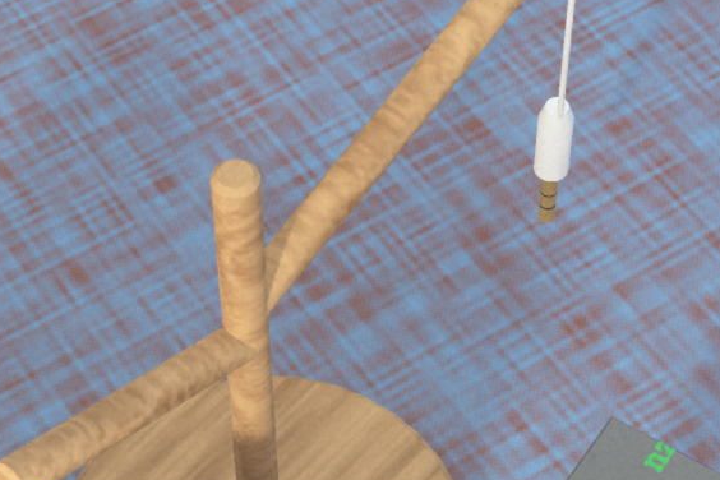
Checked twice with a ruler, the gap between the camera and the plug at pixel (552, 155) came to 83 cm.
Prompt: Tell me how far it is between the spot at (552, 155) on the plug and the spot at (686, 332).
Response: 10.1 cm.

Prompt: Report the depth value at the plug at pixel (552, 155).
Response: 83 cm.

